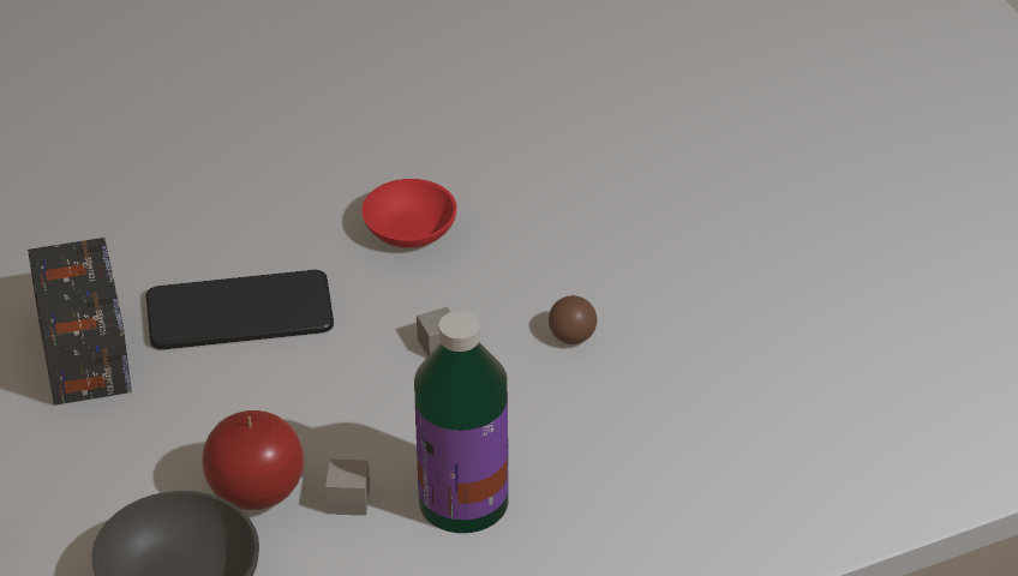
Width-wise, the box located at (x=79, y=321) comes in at 0.06 metres.
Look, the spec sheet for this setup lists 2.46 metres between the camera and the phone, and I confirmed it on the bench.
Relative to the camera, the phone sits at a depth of 2.46 metres.
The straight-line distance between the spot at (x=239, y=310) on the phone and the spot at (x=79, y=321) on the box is 0.16 metres.
